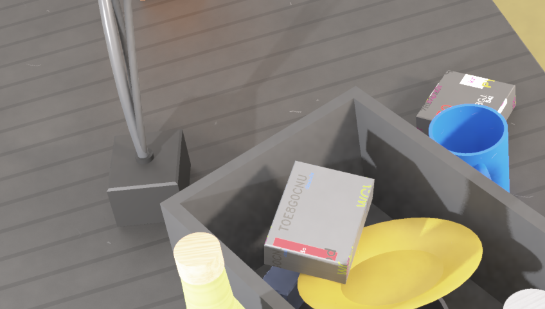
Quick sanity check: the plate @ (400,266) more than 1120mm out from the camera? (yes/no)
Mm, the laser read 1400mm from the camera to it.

Yes.

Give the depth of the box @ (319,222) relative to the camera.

About 1402mm.

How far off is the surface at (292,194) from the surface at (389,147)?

About 150mm.

